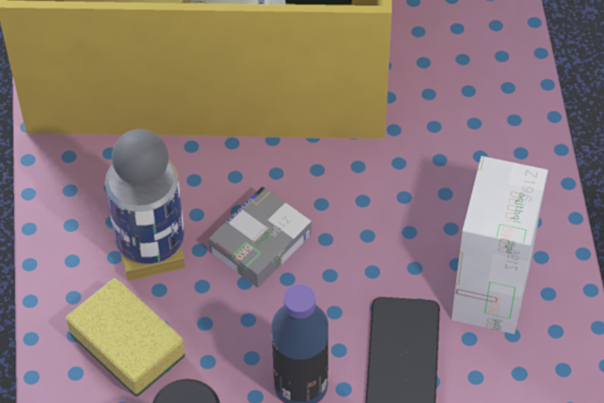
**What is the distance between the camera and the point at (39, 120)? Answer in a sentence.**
It's 2.02 m away.

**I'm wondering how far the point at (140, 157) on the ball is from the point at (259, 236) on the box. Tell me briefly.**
approx 0.19 m

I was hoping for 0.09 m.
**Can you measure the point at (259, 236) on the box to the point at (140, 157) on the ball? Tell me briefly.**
Approximately 0.19 m.

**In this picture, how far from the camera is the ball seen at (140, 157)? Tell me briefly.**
Approximately 1.8 m.

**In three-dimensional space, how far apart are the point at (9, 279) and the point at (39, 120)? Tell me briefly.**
roughly 1.01 m

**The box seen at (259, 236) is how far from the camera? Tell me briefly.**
Maybe 1.93 m.

